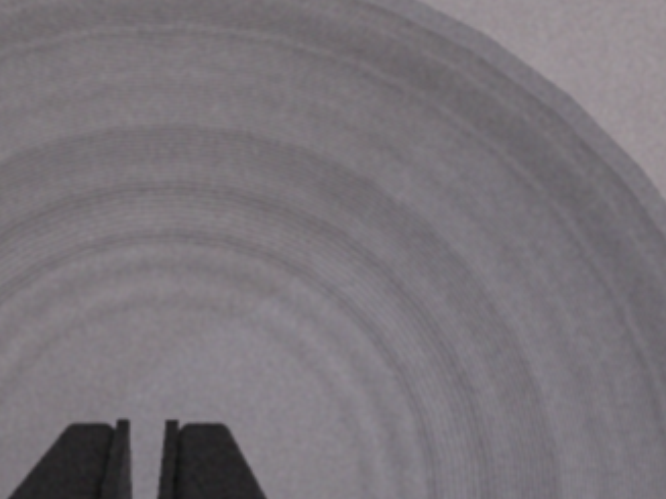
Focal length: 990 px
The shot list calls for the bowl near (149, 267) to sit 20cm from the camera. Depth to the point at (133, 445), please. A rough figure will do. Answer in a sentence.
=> The point at (133, 445) has a depth from the camera of 17cm.
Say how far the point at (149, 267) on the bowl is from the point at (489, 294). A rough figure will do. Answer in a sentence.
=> The vector from the point at (149, 267) on the bowl to the point at (489, 294) has a length of 6cm.
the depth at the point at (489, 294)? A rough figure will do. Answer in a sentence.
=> The camera sees the point at (489, 294) at a depth of 16cm.
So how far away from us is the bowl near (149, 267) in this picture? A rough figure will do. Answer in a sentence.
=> The bowl near (149, 267) has a depth from the camera of 17cm.
